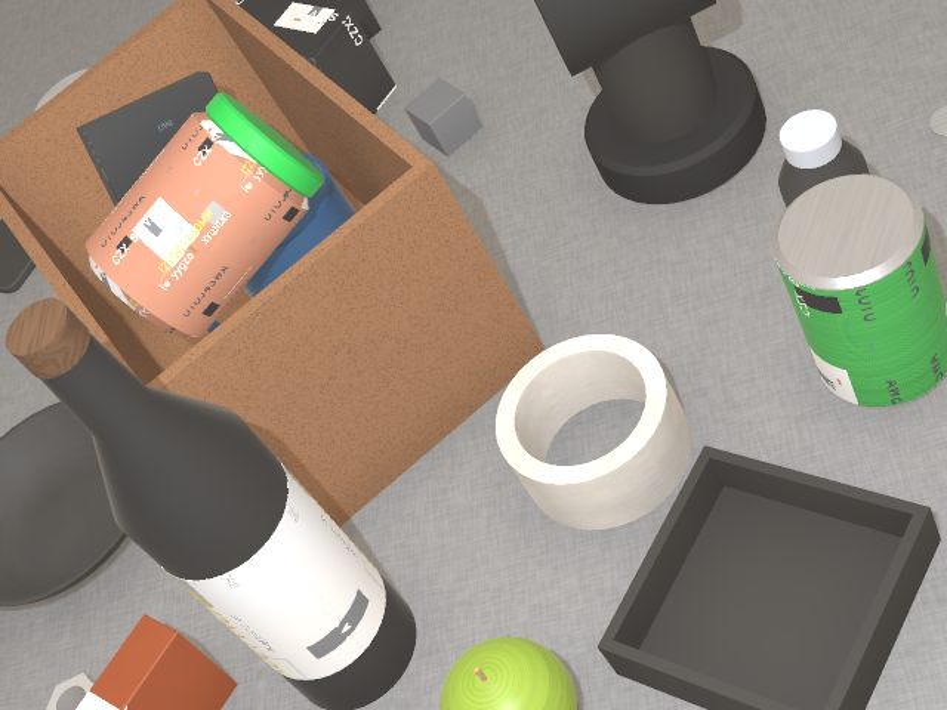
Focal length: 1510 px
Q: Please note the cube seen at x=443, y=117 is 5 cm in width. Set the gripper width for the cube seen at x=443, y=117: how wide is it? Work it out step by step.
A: True size = 5.0 cm (your figure)
Answer: 5.0 cm
